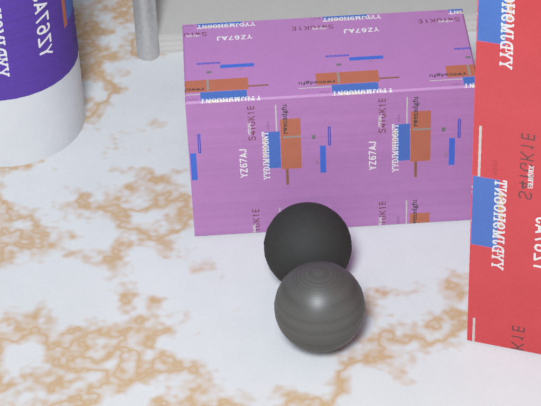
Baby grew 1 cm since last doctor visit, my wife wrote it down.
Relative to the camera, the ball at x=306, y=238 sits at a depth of 95 cm.
